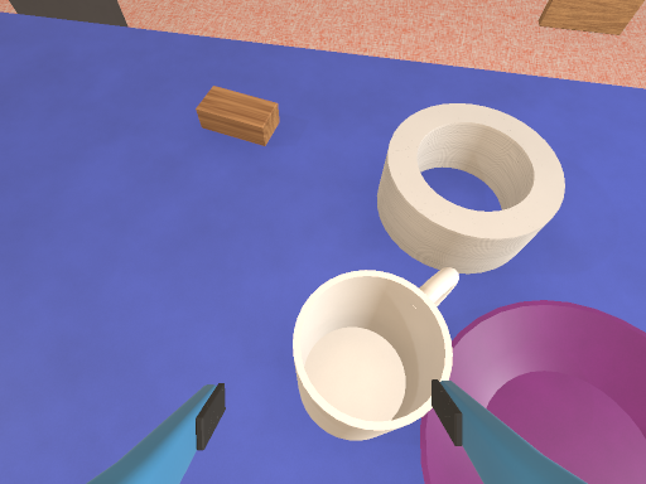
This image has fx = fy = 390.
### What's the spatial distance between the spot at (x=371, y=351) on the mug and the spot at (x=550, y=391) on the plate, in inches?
Around 4.2 inches

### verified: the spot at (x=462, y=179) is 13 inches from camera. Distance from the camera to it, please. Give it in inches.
13 inches

